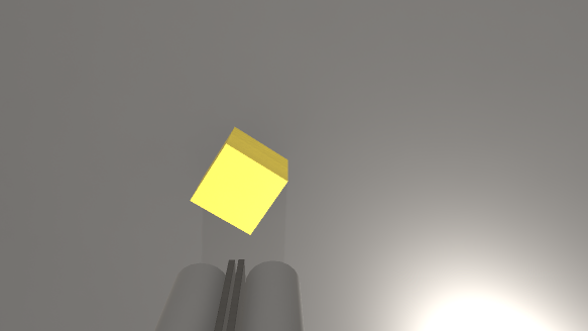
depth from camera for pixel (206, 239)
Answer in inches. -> roughly 8.2 inches
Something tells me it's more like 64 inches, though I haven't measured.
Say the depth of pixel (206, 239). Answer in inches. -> roughly 8.2 inches
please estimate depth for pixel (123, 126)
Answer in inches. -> roughly 7.5 inches
